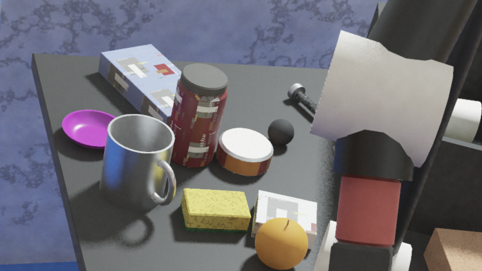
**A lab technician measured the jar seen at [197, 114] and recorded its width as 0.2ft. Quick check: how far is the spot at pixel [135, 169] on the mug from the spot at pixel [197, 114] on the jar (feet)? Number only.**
0.4

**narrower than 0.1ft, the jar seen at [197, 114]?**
no

